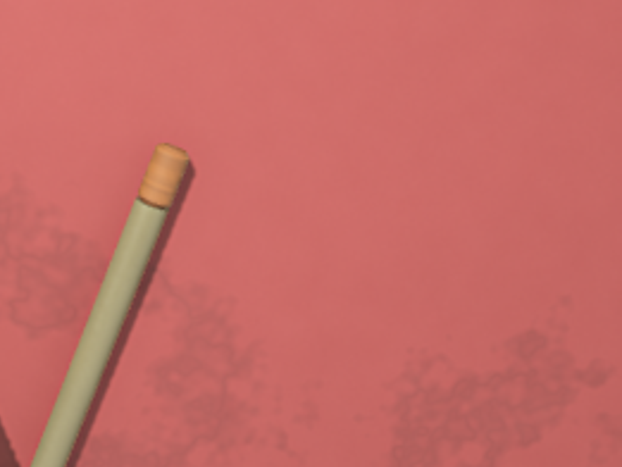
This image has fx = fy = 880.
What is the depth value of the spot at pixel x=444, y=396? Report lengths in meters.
0.199 metres
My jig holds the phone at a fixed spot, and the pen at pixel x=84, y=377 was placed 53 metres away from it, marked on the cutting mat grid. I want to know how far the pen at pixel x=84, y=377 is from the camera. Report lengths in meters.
That 53 metres doesn't fit this picture. I'd estimate 0.172 metres.
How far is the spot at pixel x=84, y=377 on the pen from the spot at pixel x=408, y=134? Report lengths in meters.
0.081 metres
